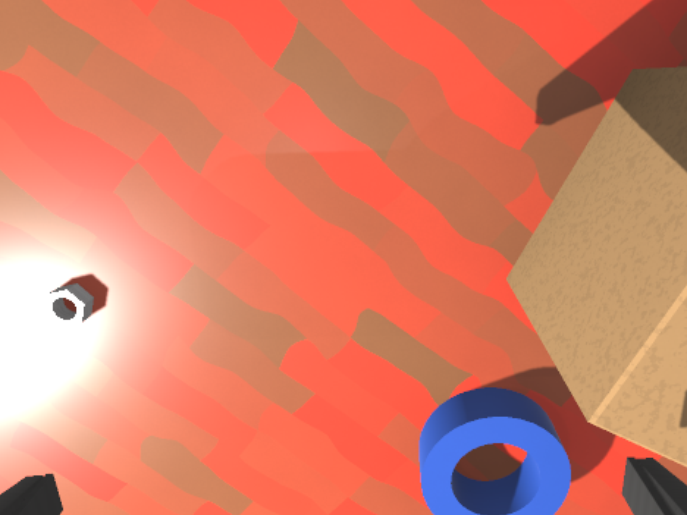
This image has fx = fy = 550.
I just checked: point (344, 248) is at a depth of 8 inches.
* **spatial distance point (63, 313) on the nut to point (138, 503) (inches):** 4
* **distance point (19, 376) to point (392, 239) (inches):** 6
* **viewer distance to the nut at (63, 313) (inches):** 9
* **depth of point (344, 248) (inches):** 8
